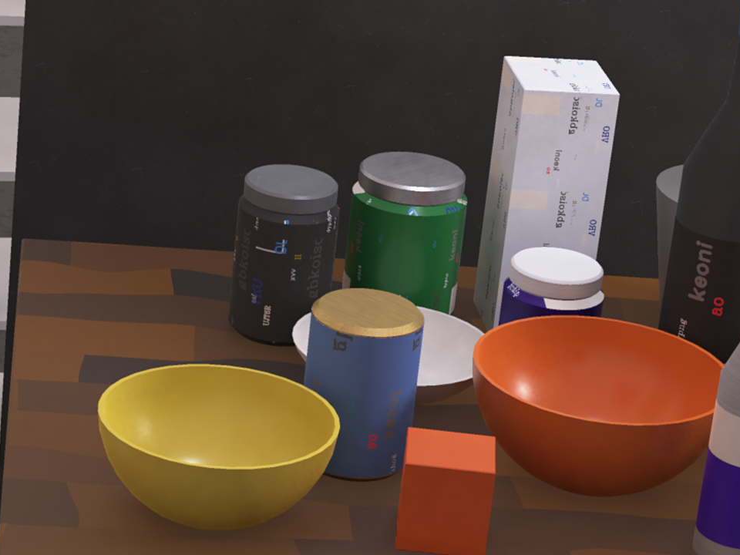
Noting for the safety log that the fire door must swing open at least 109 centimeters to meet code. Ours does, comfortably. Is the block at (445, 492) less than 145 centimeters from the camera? Nope.
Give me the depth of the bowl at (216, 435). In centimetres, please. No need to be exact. 183
